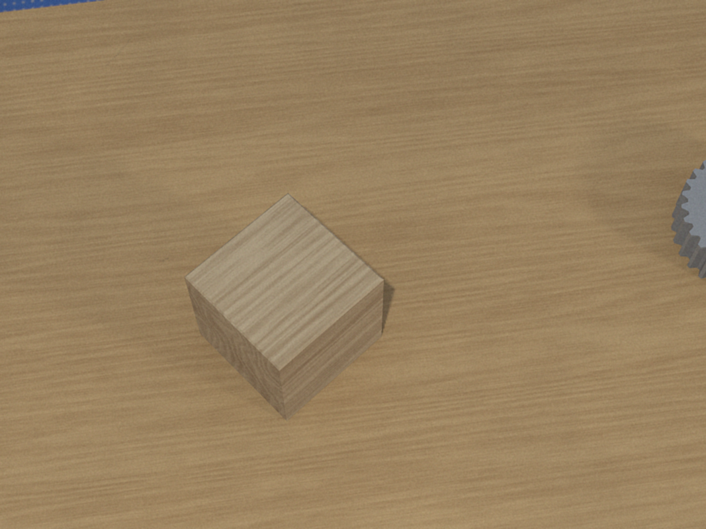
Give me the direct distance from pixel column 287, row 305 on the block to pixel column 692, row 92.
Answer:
Approx. 18.7 cm.
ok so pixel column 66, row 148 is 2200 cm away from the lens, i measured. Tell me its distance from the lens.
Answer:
2200 cm can't be right. It looks like about 43 cm.
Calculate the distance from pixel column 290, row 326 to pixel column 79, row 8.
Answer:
Approx. 18.5 cm.
